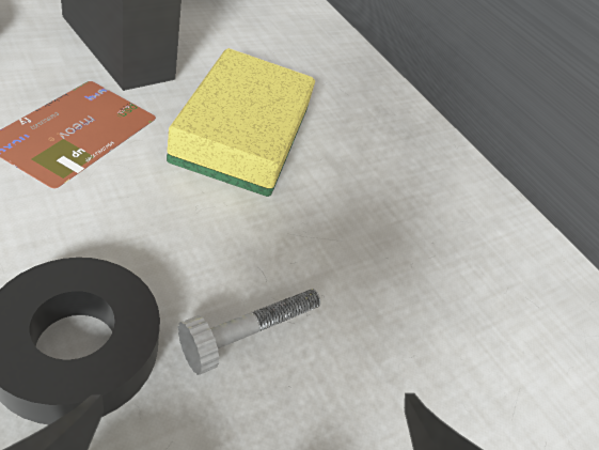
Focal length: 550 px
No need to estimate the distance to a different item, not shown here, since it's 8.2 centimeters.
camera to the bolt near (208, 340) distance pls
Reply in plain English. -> 22.9 centimeters from the camera.
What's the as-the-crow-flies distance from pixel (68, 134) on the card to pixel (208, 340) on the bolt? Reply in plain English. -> Estimated: 16.8 centimeters.
